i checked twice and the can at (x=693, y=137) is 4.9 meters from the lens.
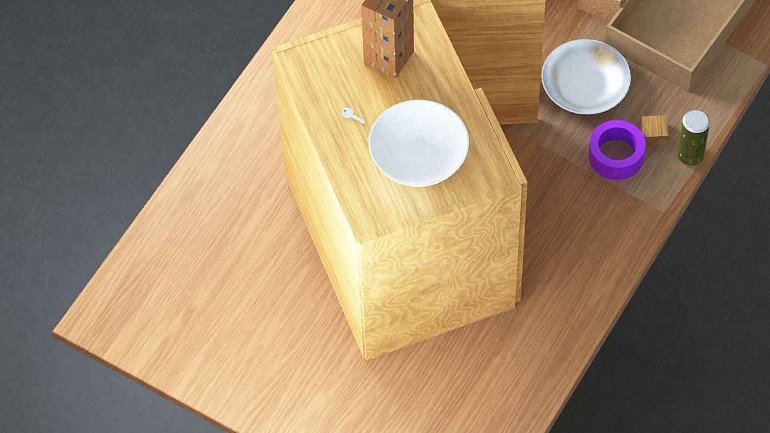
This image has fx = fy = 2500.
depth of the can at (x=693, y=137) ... 4.9 meters
